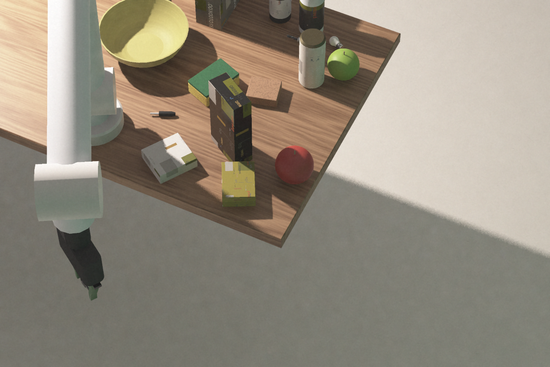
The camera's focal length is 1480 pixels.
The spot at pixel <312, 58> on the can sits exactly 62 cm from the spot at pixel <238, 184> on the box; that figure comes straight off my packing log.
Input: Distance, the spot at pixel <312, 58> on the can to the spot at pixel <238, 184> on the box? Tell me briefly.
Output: 62 cm
